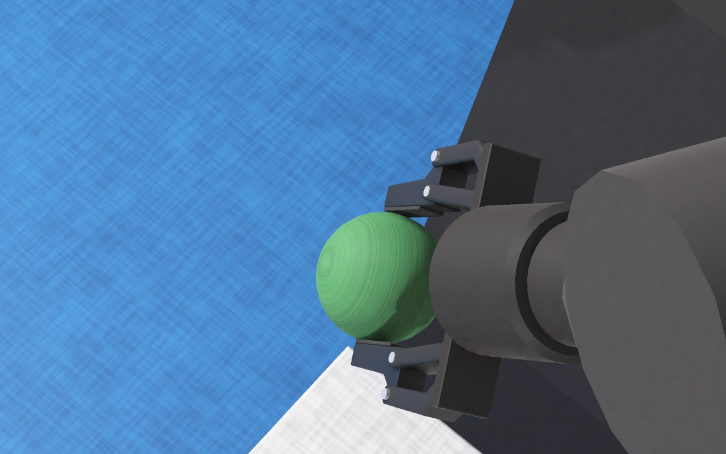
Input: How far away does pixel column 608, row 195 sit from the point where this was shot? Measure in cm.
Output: The range from the camera to pixel column 608, row 195 is 52 cm.
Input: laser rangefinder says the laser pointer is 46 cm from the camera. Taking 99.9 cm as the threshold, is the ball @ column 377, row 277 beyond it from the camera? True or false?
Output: false
